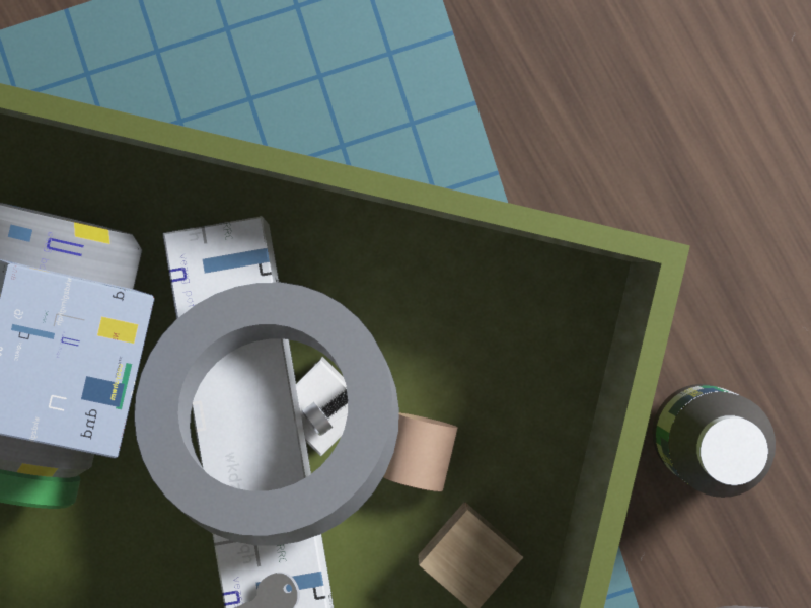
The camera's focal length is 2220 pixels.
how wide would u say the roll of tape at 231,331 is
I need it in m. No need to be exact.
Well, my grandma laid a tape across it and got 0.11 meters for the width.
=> 0.11 meters.
